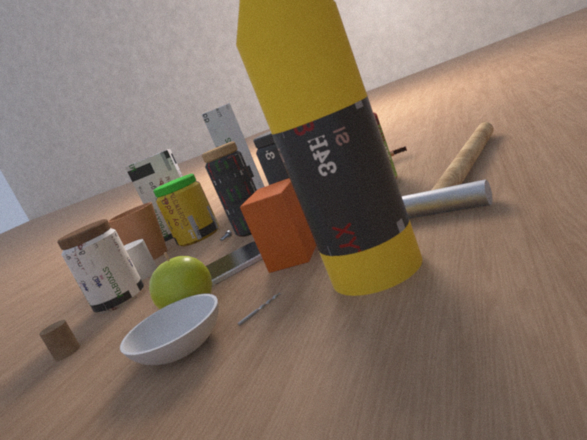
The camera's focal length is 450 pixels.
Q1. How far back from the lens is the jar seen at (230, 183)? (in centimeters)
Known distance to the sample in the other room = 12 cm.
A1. 70.6cm

